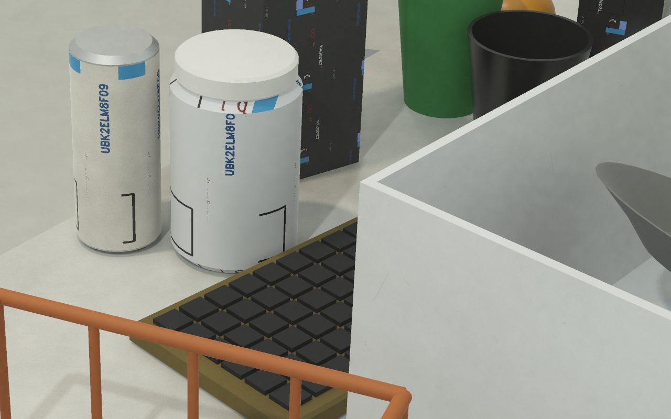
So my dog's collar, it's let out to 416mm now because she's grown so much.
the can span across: 52mm
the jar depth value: 957mm
